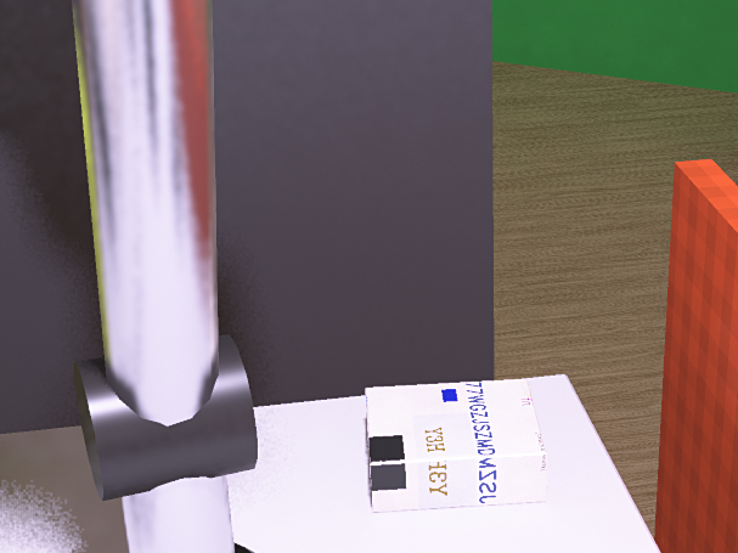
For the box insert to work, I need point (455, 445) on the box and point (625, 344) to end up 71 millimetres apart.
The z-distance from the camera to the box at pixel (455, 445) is 698 millimetres.
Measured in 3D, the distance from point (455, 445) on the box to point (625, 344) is 1792 millimetres.
